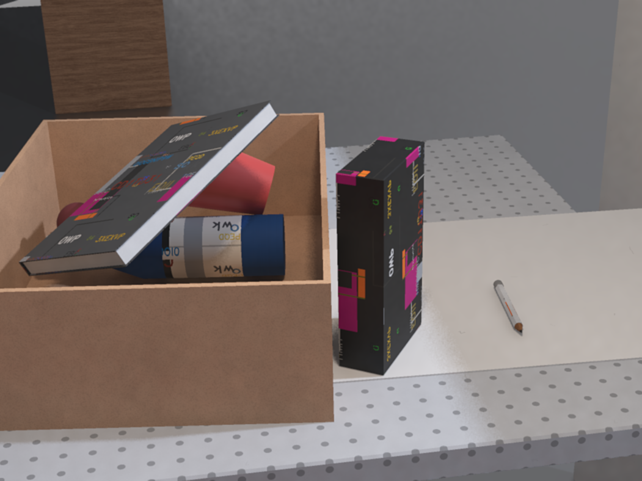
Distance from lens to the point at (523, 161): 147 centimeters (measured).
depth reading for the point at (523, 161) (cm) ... 147
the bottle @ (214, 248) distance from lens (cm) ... 111
